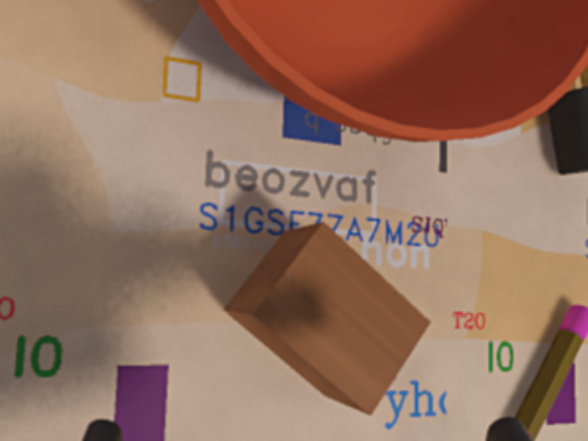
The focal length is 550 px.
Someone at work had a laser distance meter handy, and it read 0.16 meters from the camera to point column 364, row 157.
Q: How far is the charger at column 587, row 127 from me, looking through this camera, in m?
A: 0.176
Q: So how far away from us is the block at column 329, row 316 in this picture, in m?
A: 0.124
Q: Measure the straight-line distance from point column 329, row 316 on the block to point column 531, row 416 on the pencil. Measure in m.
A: 0.082
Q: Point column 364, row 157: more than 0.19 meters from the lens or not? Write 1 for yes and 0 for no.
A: 0
